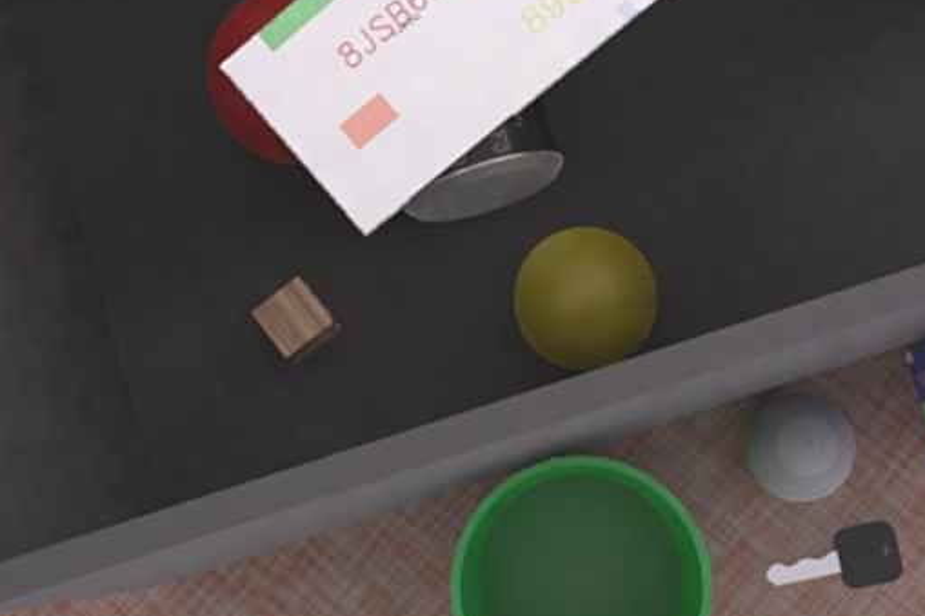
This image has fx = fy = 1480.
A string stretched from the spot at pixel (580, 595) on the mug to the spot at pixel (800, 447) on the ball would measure 11 cm.
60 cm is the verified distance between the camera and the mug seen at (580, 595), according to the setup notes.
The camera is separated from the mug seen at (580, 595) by 60 cm.
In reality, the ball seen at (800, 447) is 4 cm wide.
